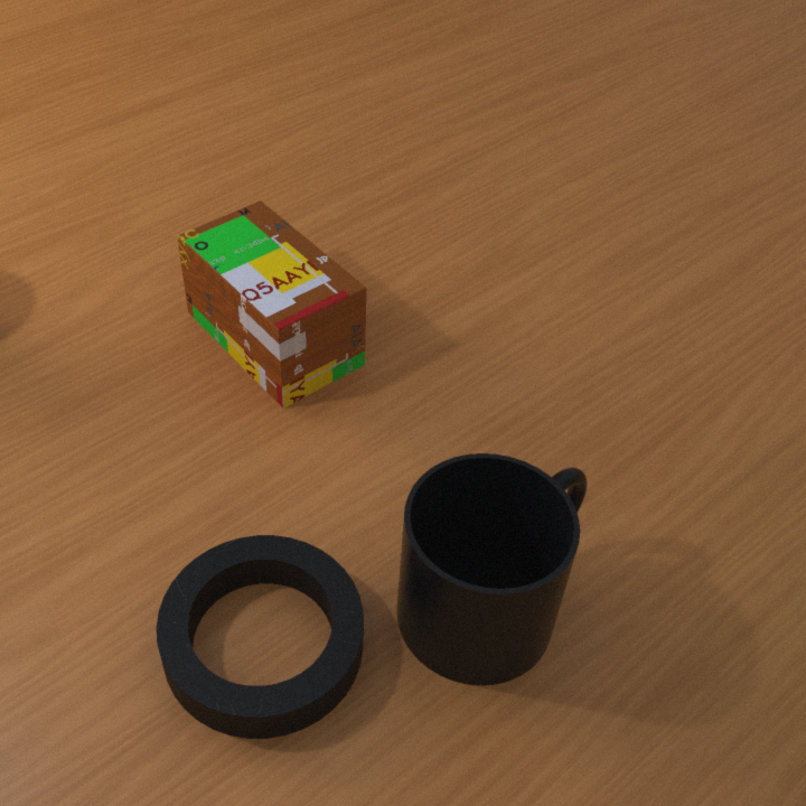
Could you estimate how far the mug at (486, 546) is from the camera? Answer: Roughly 22.1 in.
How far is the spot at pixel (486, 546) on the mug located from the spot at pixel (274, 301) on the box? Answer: ~7.9 in
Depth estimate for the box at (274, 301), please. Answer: Around 24.3 in.
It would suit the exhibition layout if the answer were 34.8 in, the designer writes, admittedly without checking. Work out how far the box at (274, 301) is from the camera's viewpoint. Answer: Around 24.3 in.
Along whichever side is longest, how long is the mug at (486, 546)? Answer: Roughly 4.7 in.
